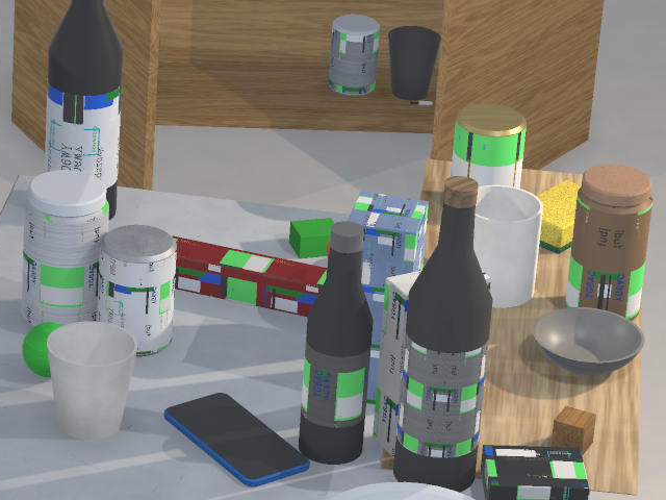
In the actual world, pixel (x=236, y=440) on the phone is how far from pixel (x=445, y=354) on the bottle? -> 0.24 meters
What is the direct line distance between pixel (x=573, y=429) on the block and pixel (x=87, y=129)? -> Estimated: 0.63 meters.
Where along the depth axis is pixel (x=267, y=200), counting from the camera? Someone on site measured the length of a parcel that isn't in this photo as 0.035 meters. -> 5.13 meters, roughly.
